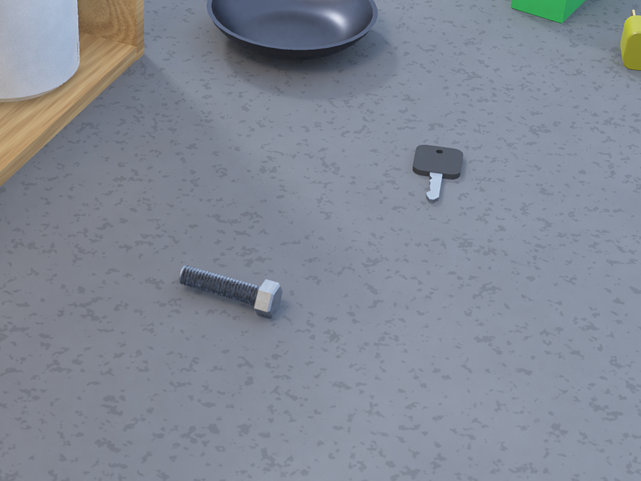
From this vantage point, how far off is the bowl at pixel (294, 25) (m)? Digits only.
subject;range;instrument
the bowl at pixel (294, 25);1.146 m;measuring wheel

1.146

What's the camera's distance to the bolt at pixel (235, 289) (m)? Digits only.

0.866

